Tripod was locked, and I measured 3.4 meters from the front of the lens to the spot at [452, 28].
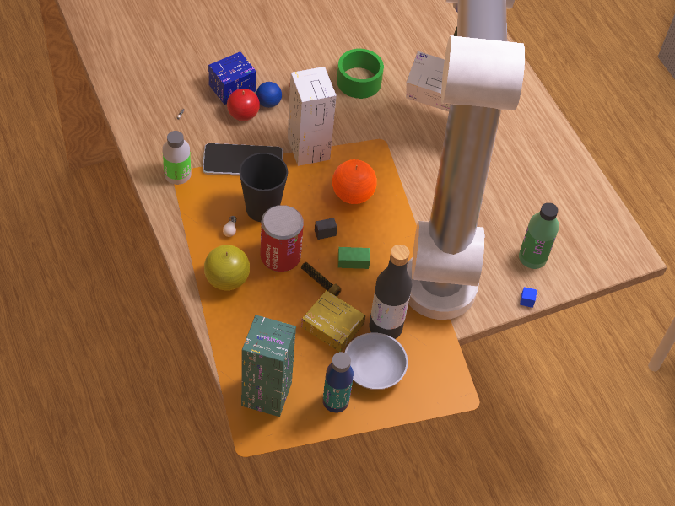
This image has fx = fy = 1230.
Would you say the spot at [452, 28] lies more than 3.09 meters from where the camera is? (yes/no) Yes.
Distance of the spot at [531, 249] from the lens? Roughly 2.9 meters.
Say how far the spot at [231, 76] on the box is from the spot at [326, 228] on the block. Roughly 0.51 meters.
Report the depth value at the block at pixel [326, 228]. Roughly 2.93 meters.
